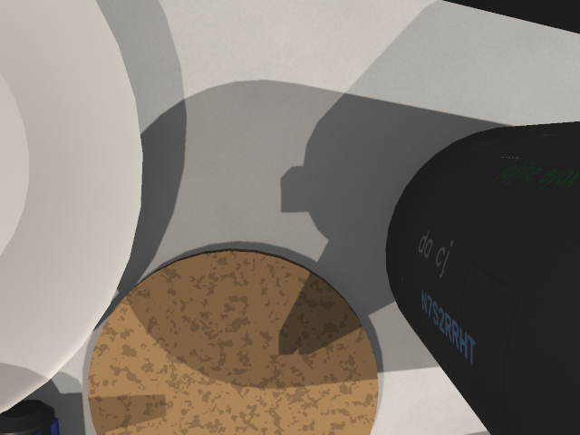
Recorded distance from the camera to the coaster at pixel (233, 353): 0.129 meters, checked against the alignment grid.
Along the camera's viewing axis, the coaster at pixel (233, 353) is 0.129 meters out.
